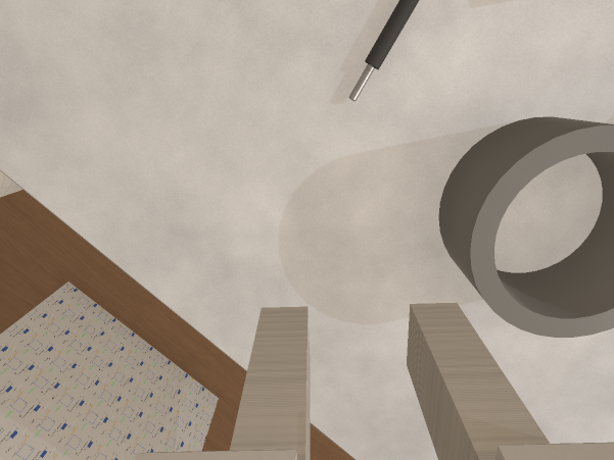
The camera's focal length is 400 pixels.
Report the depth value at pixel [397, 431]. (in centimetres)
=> 26.9cm
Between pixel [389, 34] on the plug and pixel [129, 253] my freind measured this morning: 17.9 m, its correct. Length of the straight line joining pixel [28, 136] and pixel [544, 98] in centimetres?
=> 26.2cm
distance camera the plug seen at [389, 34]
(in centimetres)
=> 18.2cm
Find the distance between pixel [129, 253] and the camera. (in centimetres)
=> 23cm
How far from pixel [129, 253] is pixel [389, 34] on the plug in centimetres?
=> It looks closer to 17.9cm, so I'd double-check that 17.9 m.
